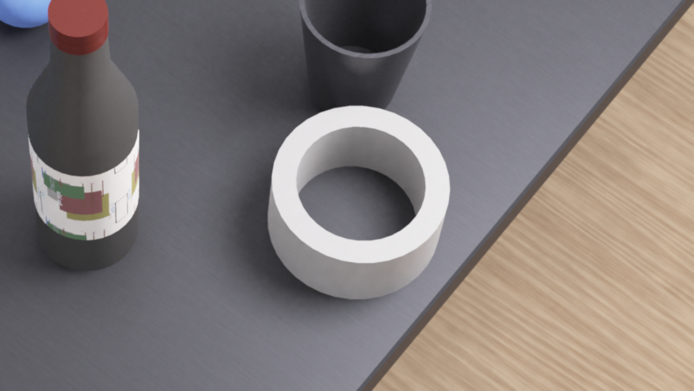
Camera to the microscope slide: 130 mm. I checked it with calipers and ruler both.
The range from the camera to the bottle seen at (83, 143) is 1122 mm.
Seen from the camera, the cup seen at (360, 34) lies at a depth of 1325 mm.
